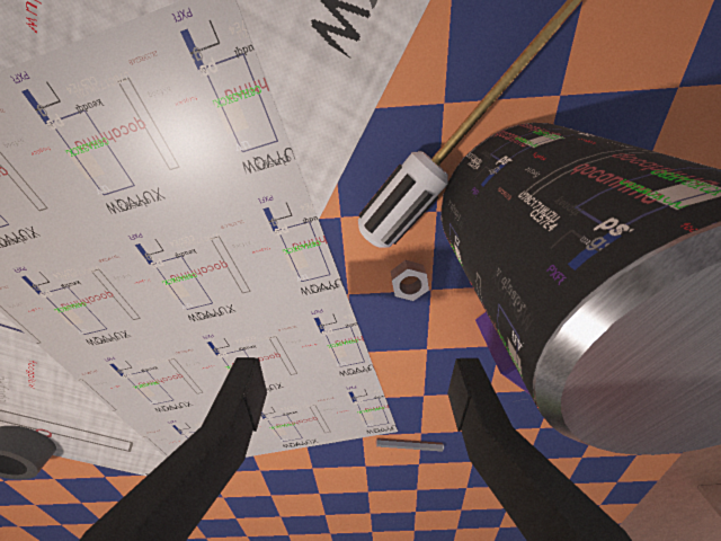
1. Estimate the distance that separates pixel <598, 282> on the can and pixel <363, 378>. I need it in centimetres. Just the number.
19.2
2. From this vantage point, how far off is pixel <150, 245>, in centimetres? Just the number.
17.4
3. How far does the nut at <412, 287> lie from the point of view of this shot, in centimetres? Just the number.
18.6
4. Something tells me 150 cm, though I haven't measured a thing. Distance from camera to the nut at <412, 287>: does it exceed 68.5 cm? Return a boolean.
False
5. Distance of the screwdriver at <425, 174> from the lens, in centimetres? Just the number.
13.4
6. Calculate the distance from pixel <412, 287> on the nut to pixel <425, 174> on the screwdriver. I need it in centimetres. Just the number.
7.3
